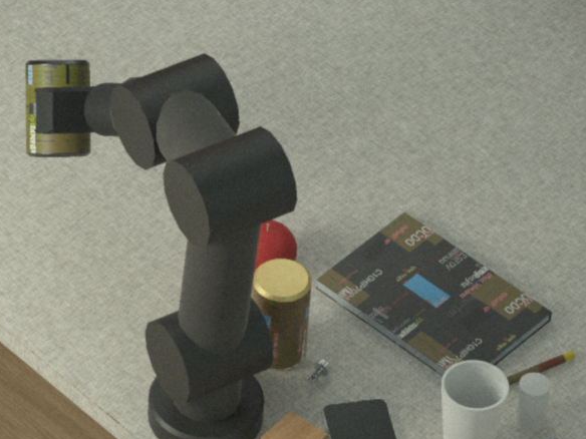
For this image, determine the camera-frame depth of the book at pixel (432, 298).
About 5.19 metres.
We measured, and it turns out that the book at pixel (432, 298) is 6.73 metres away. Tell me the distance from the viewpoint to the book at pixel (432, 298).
6.73 metres.
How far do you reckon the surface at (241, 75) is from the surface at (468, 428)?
About 0.88 metres.
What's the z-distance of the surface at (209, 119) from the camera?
About 6.27 metres.
